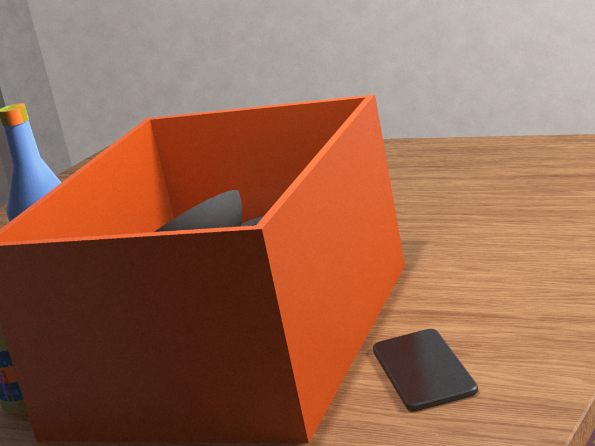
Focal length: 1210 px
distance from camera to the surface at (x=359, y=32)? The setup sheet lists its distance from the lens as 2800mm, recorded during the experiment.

2800mm

